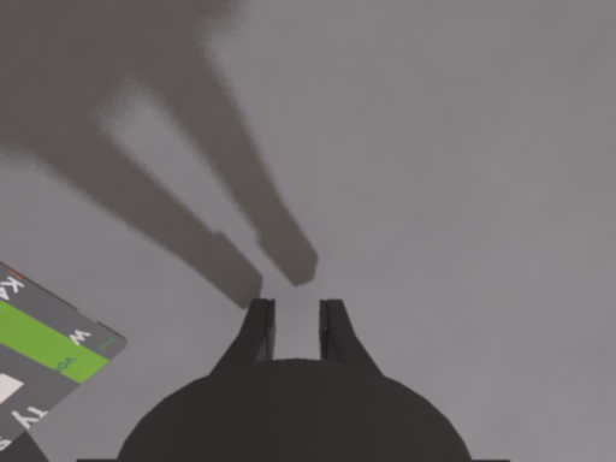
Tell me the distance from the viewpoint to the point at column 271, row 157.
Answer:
5.3 in
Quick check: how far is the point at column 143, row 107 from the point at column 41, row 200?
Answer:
1.5 in
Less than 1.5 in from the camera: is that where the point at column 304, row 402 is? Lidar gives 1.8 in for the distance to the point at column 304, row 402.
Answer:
no
